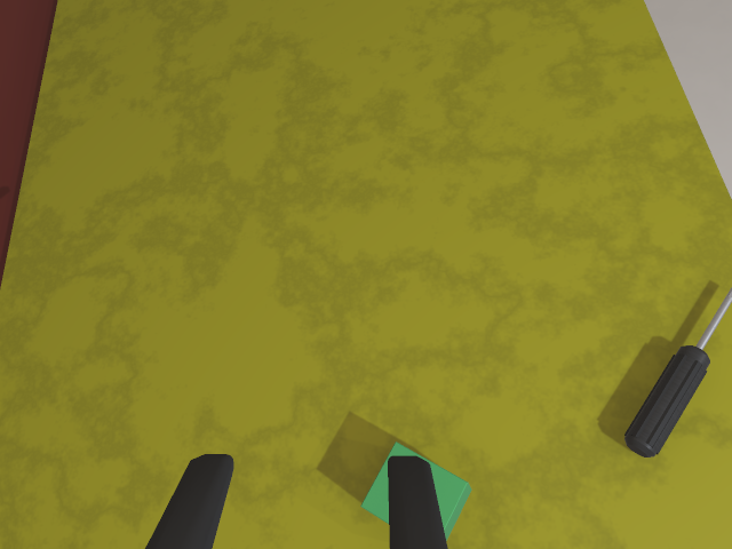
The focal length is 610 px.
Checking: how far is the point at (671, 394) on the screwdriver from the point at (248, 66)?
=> 49.6 cm.
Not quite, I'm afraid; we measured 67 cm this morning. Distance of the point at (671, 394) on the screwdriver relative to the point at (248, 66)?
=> 67 cm.
